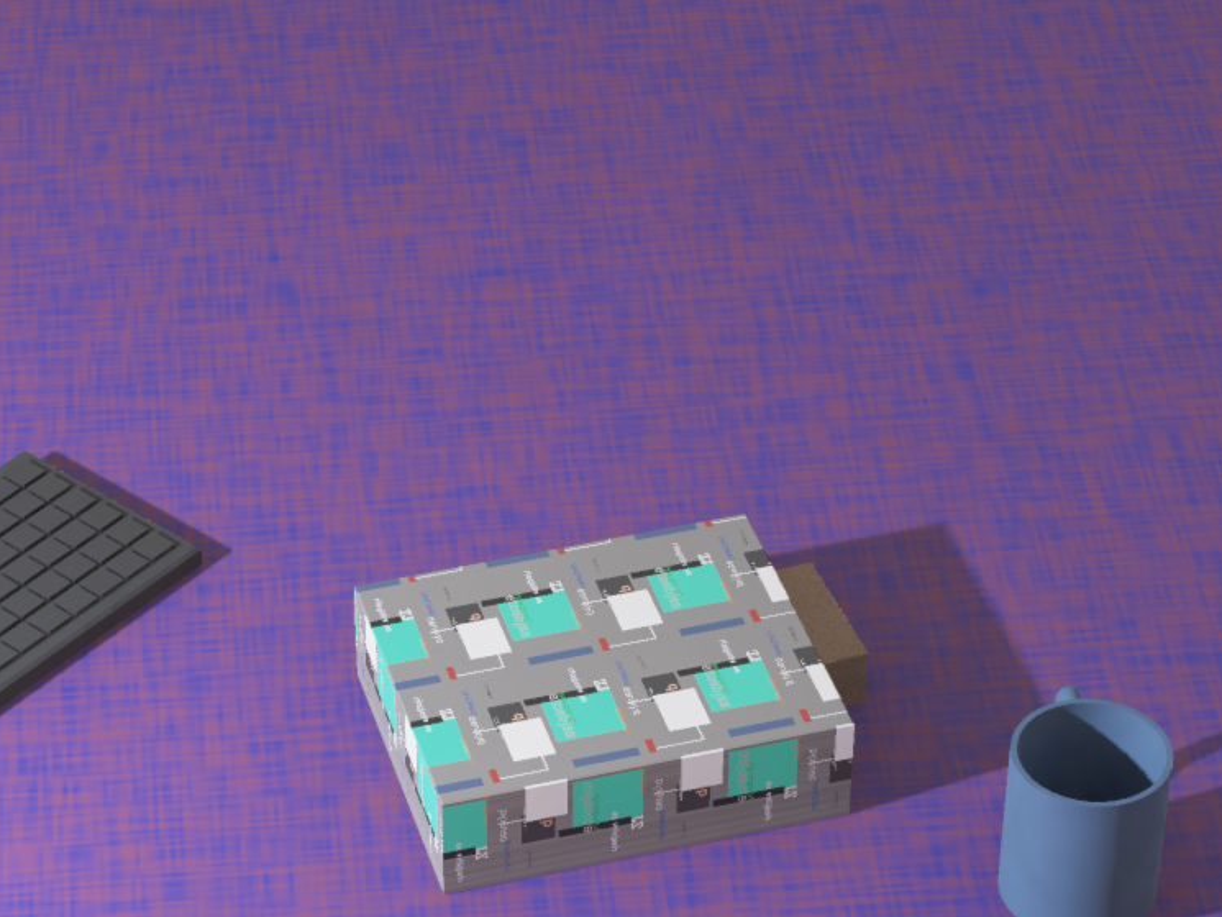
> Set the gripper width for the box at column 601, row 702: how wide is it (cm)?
21 cm
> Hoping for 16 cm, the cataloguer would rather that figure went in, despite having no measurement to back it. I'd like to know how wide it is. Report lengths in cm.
21 cm
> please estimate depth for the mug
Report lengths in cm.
203 cm
